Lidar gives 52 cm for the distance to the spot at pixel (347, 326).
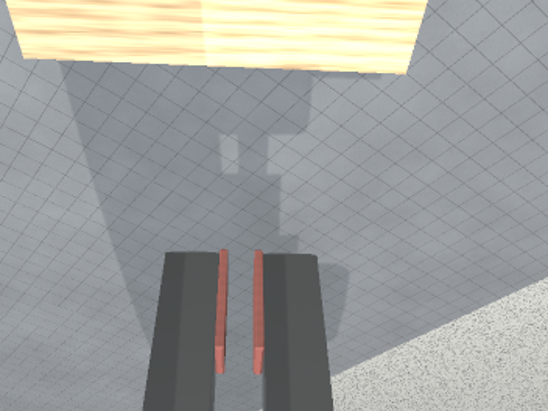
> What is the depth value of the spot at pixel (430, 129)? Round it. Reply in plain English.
The range from the camera to the spot at pixel (430, 129) is 33 cm.
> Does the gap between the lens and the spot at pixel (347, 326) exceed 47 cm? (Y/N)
Y
